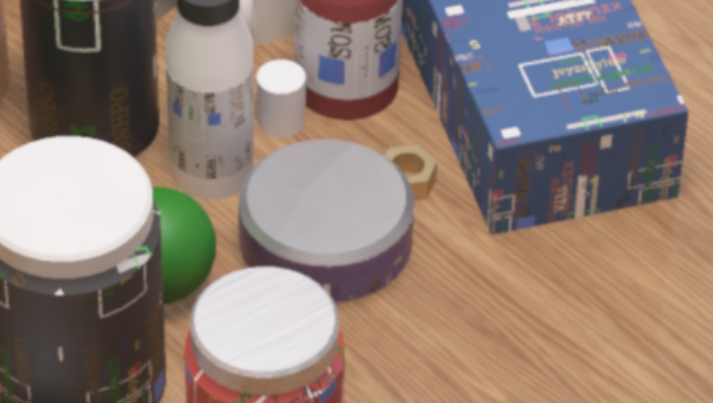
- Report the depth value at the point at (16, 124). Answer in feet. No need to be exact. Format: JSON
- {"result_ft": 5}
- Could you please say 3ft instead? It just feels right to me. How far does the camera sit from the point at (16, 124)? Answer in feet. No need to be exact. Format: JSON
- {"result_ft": 5}
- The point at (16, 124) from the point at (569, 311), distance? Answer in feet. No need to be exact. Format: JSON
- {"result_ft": 1}
